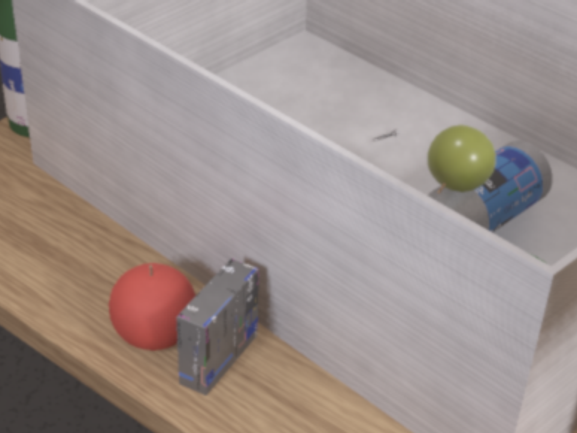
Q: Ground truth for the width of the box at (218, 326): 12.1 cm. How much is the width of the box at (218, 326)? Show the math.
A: True span = 12.1 cm, as given
Answer: 12.1 cm
